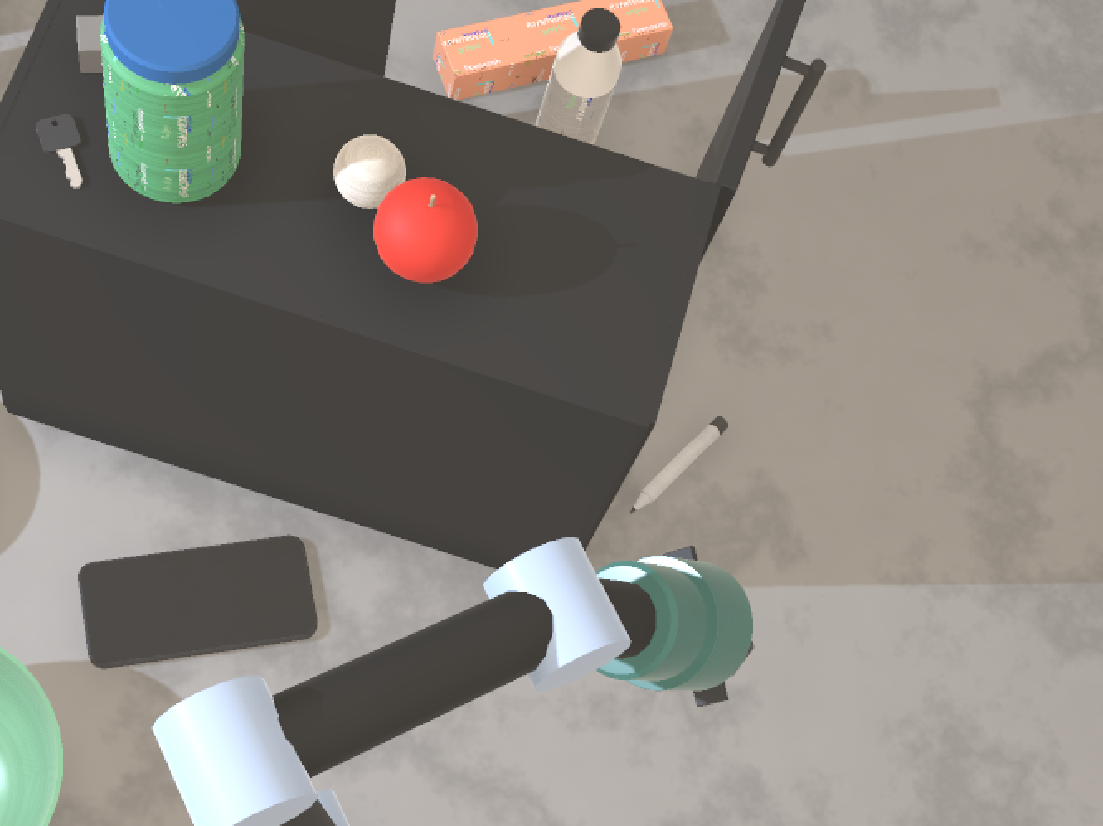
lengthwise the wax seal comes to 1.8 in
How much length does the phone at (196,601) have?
6.3 in
